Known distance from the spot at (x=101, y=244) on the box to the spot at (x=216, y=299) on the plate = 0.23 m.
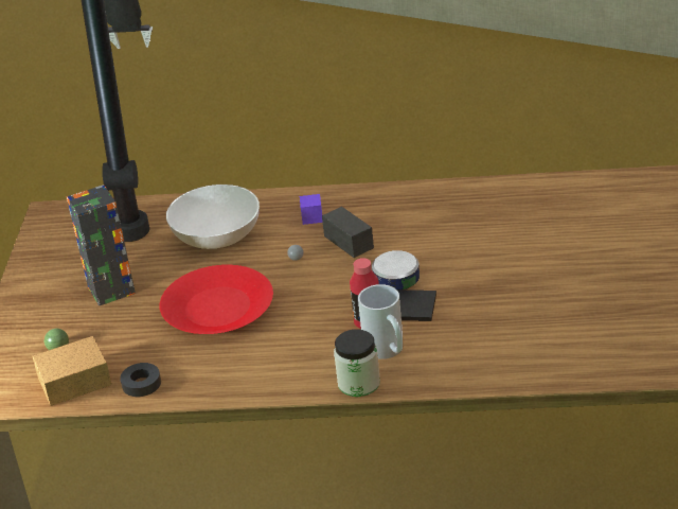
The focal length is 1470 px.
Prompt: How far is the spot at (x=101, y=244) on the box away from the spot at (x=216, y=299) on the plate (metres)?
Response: That's given as 0.23 m.

